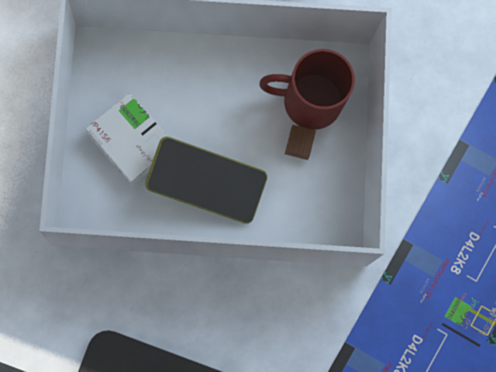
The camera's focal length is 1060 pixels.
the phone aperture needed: 0.07 m.
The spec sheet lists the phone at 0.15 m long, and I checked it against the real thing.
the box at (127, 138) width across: 0.08 m.
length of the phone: 0.15 m.
